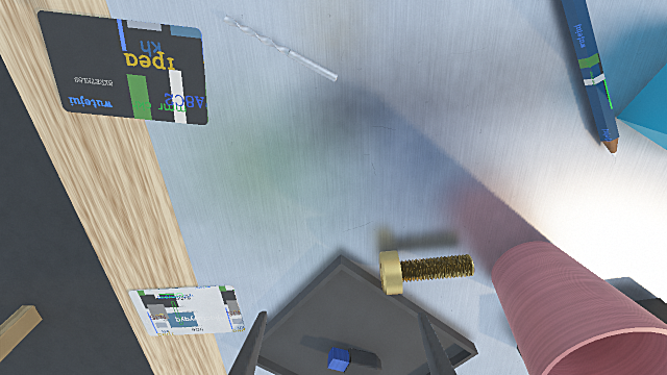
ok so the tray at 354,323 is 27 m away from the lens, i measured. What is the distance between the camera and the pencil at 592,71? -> ~17cm
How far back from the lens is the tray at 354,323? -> About 27cm, going by the photo. Is 27 m a typo?
